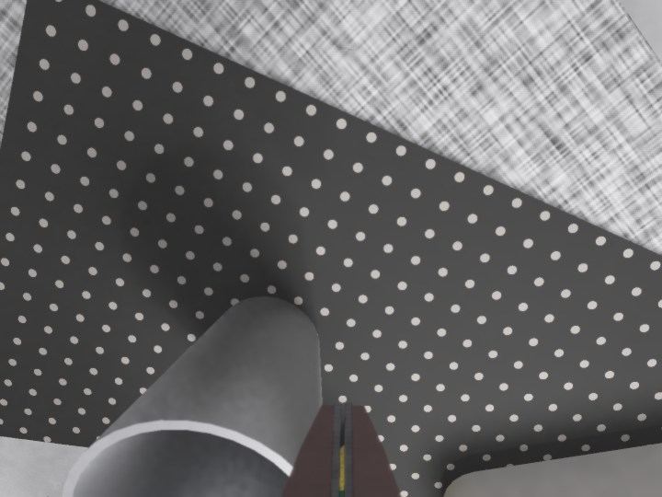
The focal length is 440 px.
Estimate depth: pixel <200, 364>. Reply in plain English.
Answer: That's 15.1 centimeters.
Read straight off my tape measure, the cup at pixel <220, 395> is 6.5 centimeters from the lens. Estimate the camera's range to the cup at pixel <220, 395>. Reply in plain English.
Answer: It's 6.5 centimeters, as stated.
